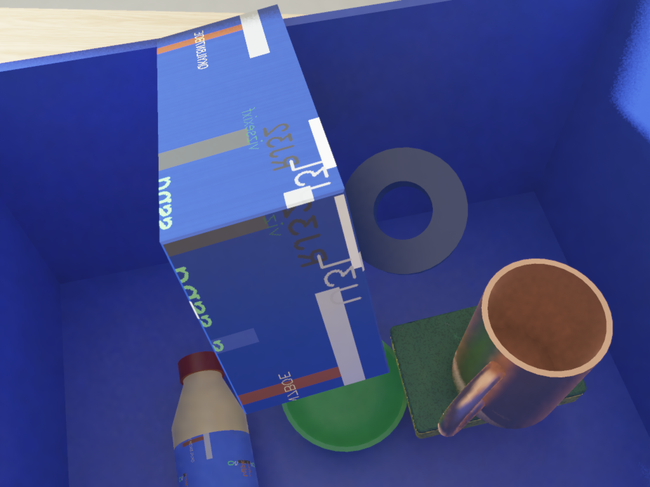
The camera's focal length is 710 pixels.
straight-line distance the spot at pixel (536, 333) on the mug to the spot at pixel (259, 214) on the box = 10 inches.
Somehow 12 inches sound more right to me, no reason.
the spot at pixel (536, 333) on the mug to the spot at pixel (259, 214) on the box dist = 10 inches.
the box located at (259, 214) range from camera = 10 inches.
